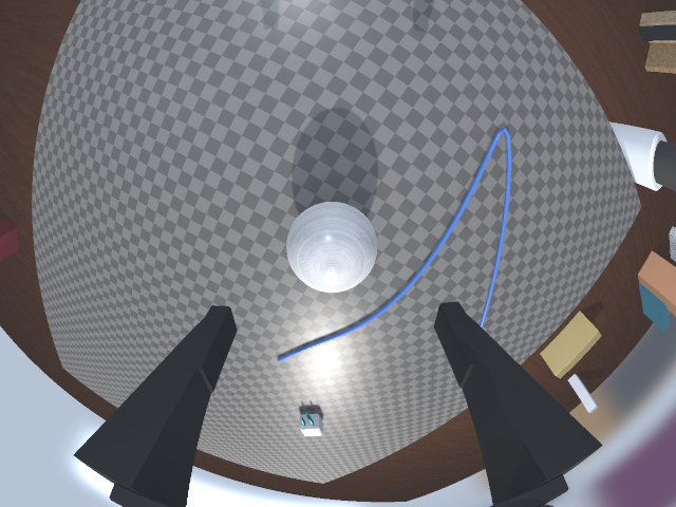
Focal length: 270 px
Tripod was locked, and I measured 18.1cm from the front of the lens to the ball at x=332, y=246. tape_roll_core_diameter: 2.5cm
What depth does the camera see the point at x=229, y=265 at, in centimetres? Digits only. 26.6
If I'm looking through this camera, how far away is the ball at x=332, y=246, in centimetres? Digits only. 18.1
